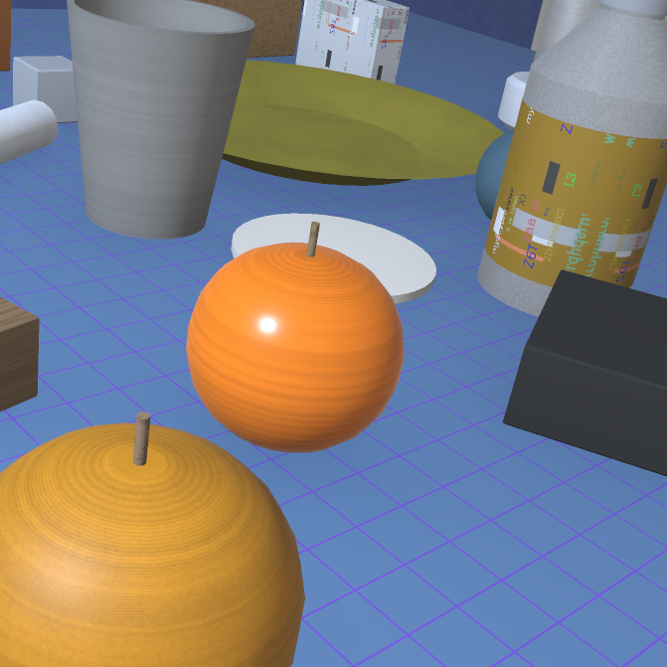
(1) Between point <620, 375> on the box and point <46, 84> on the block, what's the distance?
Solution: 38 centimetres
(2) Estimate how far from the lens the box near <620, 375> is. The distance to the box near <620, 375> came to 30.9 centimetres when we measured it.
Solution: 30.9 centimetres
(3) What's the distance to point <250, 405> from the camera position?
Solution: 26.5 centimetres
